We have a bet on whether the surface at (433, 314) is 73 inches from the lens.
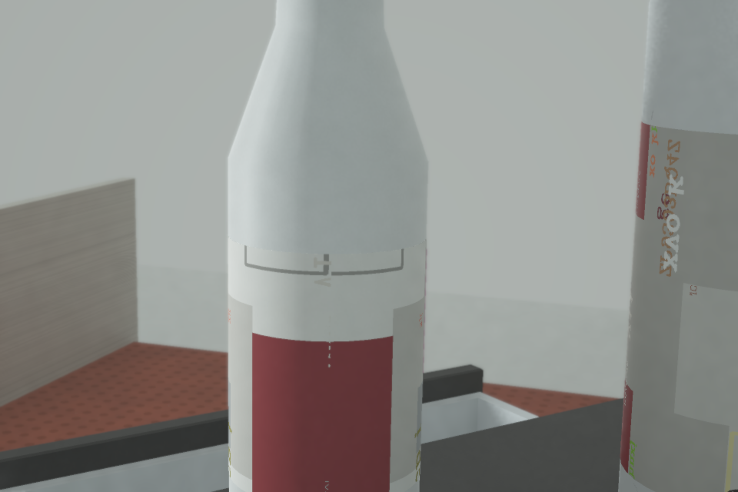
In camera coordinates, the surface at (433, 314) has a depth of 193.7 inches.
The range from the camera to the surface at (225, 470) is 23 inches.
